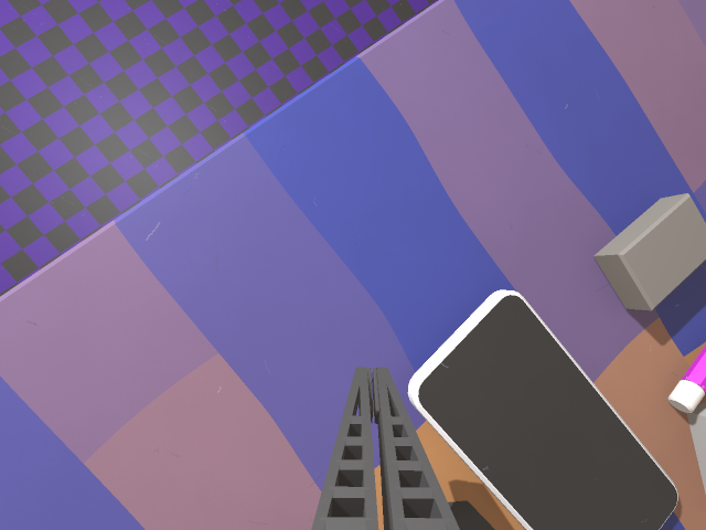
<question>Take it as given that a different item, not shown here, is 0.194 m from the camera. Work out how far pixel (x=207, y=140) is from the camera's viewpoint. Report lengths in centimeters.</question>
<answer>Approximately 98.5 cm.</answer>
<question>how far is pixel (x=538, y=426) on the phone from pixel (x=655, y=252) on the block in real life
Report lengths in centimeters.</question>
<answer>Around 9.6 cm, point to point.</answer>
